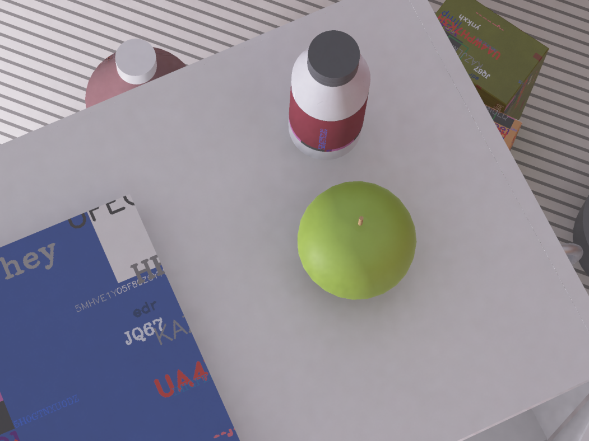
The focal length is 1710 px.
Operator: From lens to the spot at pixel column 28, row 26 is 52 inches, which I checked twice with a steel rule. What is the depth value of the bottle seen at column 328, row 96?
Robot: 32.4 inches
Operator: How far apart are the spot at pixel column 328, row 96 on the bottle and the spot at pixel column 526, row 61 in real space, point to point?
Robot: 15.3 inches
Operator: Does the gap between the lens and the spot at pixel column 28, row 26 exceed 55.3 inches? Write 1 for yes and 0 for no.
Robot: 0
